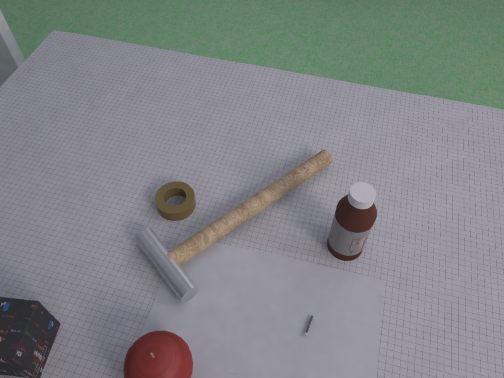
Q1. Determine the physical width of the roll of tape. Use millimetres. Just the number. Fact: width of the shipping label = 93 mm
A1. 56

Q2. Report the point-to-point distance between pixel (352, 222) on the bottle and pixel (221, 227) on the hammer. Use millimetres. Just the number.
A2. 177

